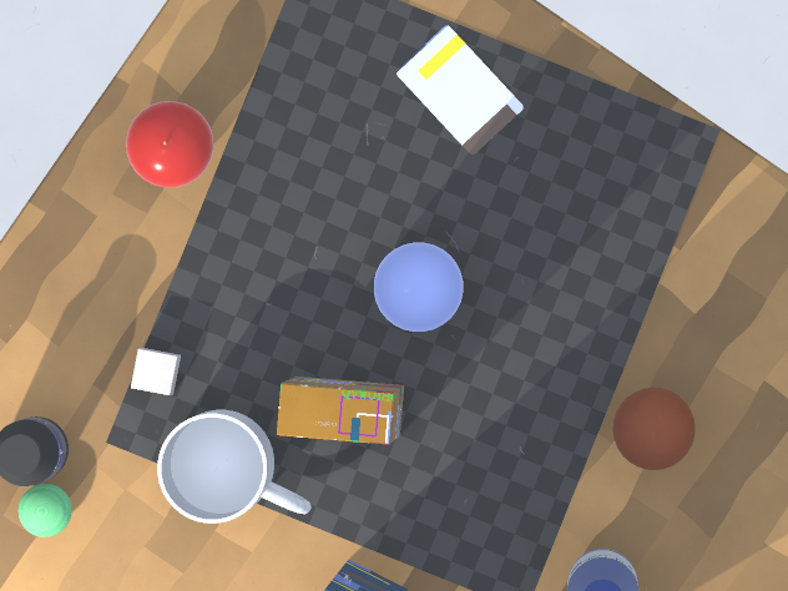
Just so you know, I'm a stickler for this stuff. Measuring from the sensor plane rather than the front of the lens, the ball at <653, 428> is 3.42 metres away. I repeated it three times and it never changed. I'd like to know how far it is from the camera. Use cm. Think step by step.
Depth: about 342.0 cm (from the question)
So the depth is 342.0 cm.
